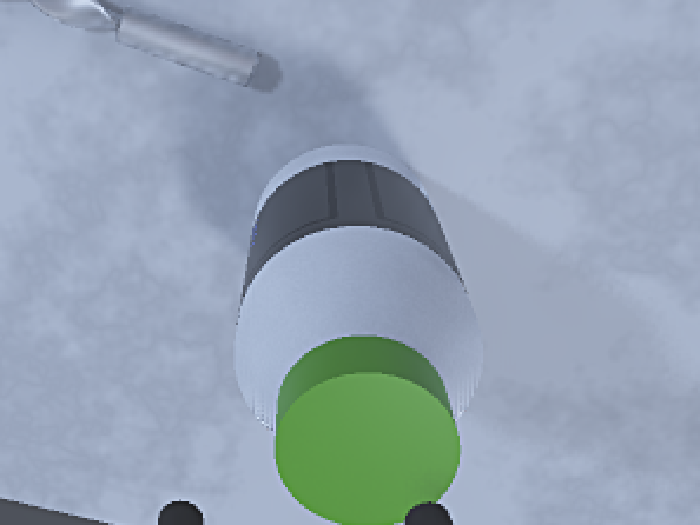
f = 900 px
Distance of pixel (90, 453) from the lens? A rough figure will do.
0.27 meters
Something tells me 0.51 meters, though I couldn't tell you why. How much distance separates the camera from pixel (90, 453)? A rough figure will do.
0.27 meters
